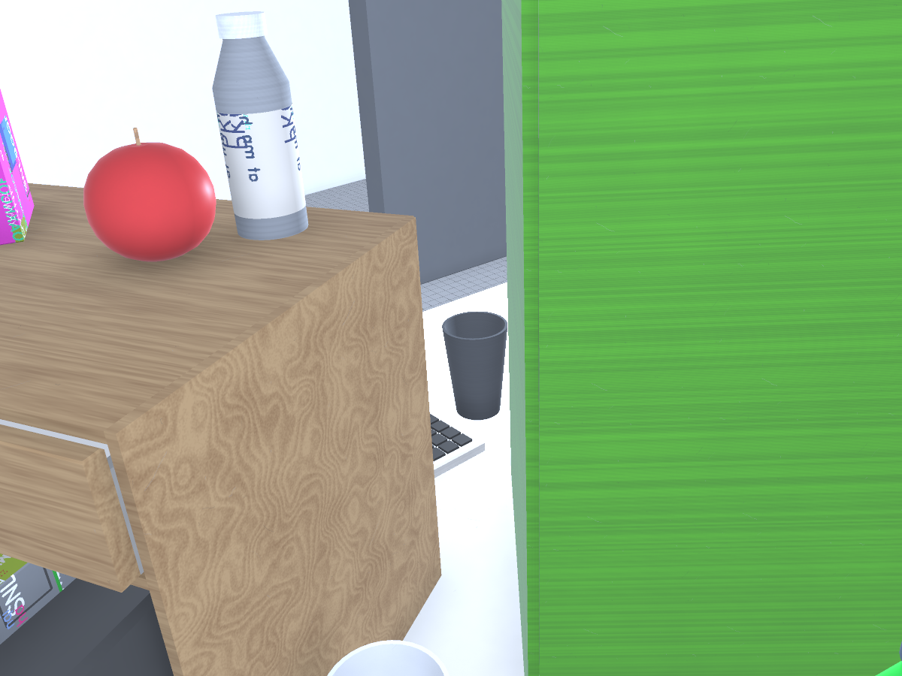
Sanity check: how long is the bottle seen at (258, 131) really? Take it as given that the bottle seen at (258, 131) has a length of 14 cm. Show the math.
True size ≈ 14.0 cm, as given
Answer: 14.0 cm
